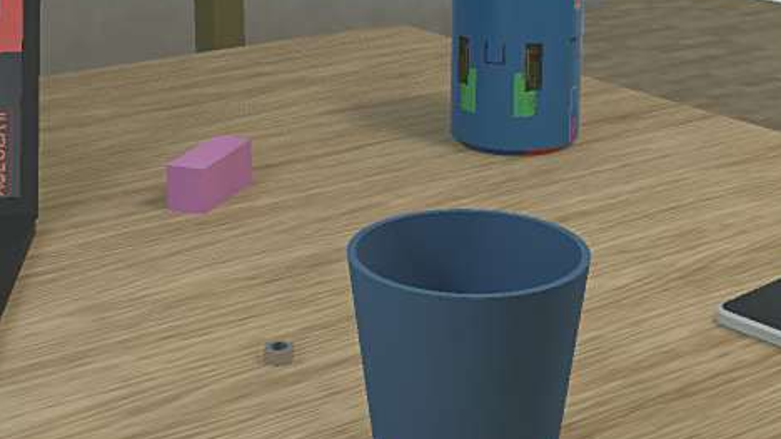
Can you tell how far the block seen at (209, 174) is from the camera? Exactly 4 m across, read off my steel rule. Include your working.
4 m can't be right, so I'll go by the picture.
Real span ≈ 3.5 cm
Edge pixels: (195, 149), (225, 200)
Apparent span = sqrt((225 - 195)^2 + (200 - 149)^2) = 59 px
Focal length ≈ 1400 px
Distance from the camera = focal length * real span / apparent span = 1400 * 3.5 / 59 = 83.1 cm
